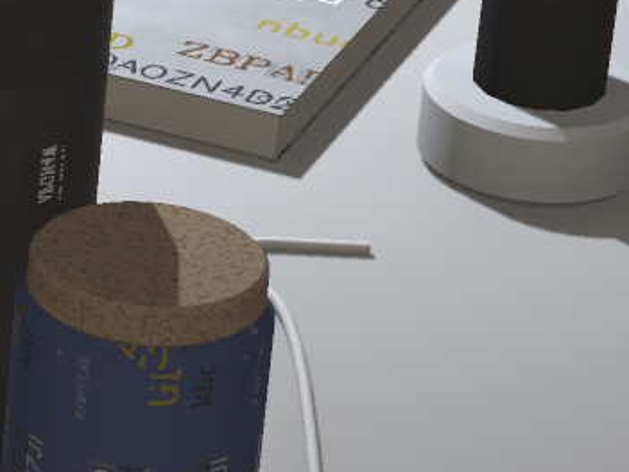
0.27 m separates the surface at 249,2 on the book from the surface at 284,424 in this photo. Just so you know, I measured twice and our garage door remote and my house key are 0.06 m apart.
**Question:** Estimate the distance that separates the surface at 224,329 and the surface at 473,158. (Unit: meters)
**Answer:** roughly 0.31 m

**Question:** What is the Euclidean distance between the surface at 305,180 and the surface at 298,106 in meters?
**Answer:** roughly 0.03 m

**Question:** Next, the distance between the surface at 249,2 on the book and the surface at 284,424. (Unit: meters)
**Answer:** 0.27 m

